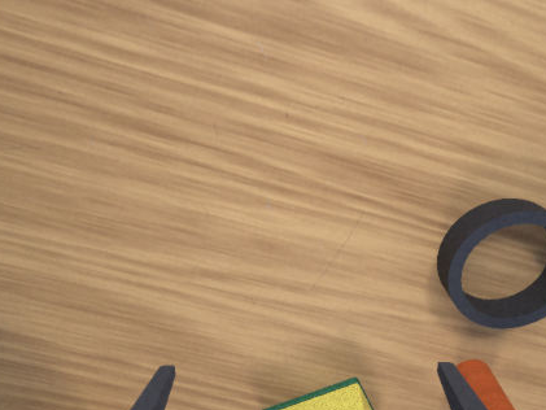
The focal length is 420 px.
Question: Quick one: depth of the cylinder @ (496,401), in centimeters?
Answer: 30.4 cm

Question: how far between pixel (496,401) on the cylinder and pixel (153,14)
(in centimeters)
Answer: 35.7 cm

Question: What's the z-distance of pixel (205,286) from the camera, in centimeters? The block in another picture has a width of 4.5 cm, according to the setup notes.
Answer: 32.7 cm

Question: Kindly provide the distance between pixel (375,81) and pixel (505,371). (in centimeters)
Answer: 27.1 cm

